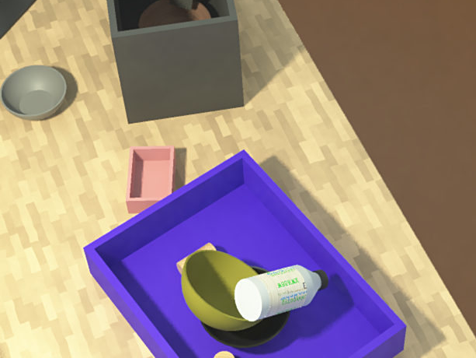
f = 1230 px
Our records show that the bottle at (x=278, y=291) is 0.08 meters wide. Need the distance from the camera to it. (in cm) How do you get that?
True size ≈ 8.0 cm (your figure)
Edge pixels: (276, 270), (287, 311)
Apparent size = √((287 - 276)² + (311 - 270)²) = 42 px
Distance from the camera = focal length × true size / apparent size = 1230 × 8.0 / 42 = 234.3 cm
